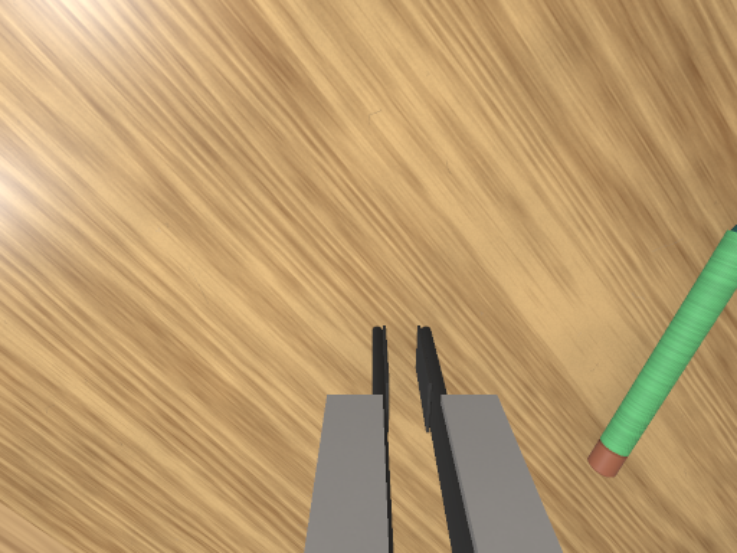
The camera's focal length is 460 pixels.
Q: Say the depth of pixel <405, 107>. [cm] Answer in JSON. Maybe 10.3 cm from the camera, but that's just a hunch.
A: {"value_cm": 14}
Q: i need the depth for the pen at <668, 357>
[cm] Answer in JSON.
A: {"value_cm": 16}
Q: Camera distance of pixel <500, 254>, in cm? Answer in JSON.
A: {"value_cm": 15.6}
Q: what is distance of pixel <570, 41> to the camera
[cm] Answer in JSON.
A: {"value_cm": 13.5}
